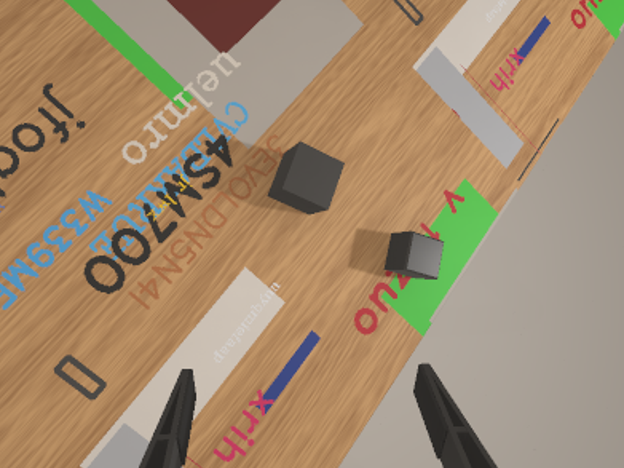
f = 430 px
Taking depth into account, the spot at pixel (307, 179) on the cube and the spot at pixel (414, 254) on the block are 0.1 m apart.
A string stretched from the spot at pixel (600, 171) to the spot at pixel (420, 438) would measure 1.02 m.
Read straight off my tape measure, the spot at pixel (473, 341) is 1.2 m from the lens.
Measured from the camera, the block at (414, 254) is 0.32 m away.
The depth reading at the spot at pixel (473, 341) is 1.2 m.
